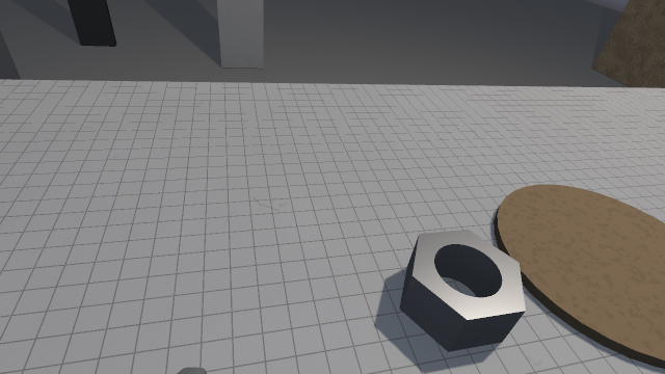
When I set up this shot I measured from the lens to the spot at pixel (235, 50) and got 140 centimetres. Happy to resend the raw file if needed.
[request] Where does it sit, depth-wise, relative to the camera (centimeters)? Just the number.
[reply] 140
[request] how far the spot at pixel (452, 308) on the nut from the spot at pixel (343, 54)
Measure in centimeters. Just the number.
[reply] 175.5
